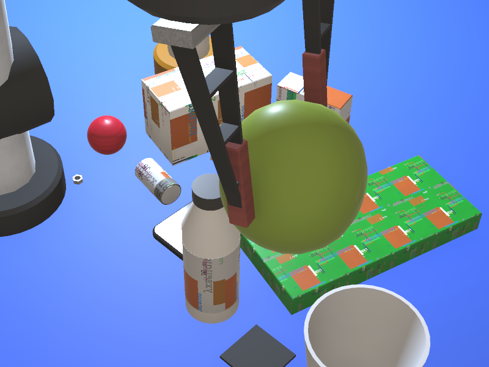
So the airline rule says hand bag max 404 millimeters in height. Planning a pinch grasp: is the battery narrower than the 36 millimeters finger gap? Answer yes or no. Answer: Yes.
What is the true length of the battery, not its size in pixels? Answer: 56 millimeters.
